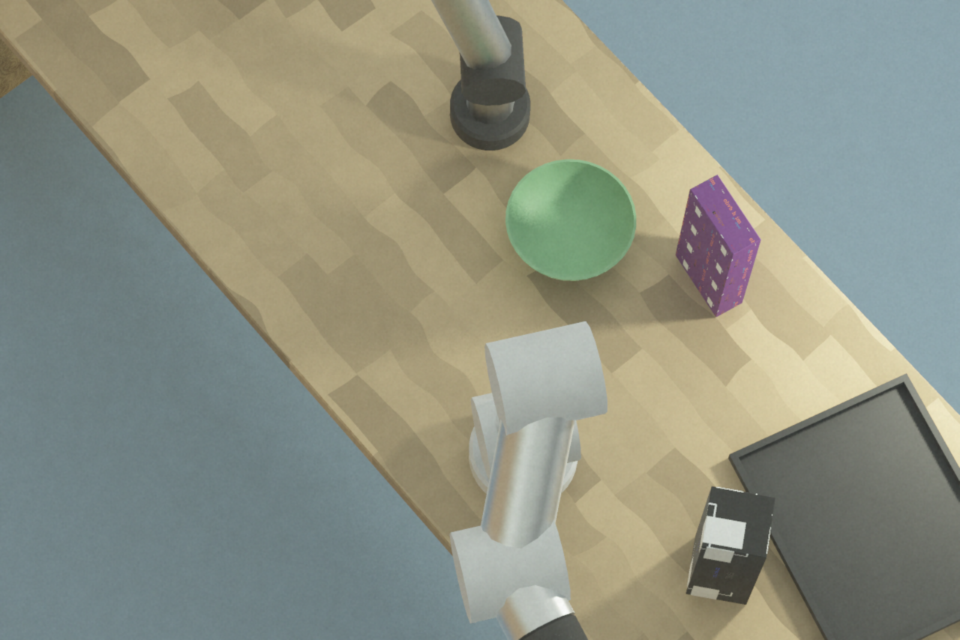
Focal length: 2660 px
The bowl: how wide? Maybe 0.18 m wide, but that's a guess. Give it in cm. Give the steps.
Distance ≈ 302.2 cm
Endpoints: (526, 174), (615, 264)
Apparent size = √((615 − 526)² + (264 − 174)²) = 127 px
Real size = distance × apparent size / focal length = 302.2 × 127 / 2660 = 14.4 cm
